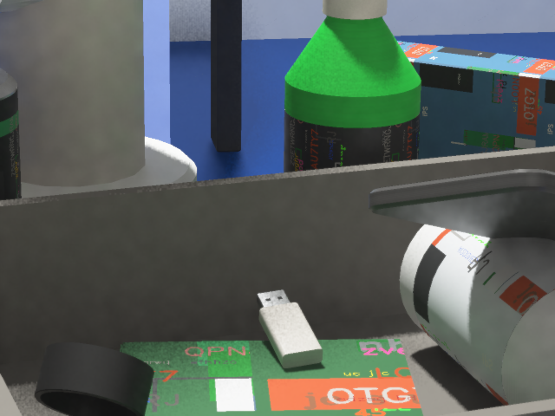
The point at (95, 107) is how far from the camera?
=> Roughly 92.7 cm from the viewpoint.
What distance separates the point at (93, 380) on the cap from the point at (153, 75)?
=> My estimate is 204.5 cm.
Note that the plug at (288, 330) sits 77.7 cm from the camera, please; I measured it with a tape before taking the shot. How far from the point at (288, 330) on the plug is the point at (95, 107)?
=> Straight line: 20.4 cm.
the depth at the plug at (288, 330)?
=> It's 77.7 cm.
